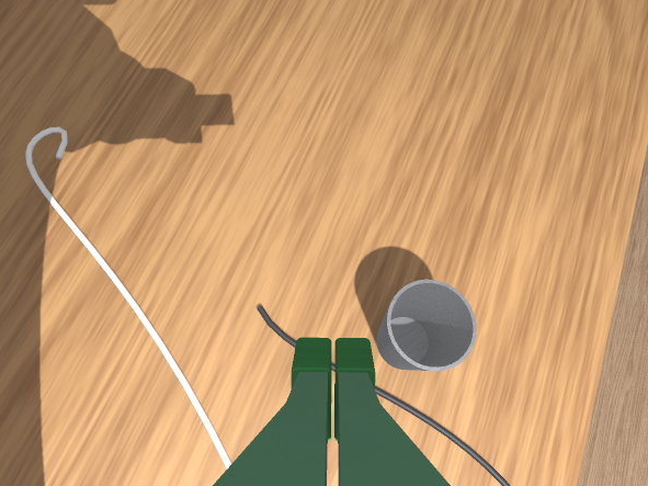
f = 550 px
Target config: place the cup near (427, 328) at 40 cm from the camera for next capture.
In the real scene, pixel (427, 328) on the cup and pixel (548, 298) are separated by 13.7 cm, point to point.
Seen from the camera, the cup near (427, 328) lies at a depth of 51.5 cm.
